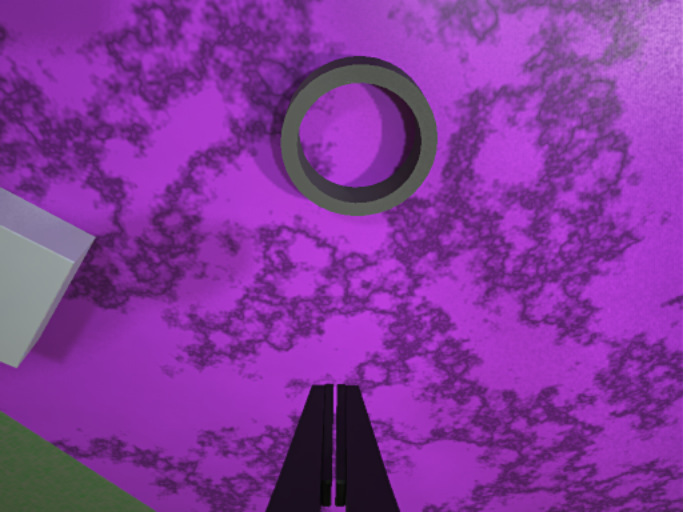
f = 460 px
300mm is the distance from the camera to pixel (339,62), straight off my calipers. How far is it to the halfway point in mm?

150

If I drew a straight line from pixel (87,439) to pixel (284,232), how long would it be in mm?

382

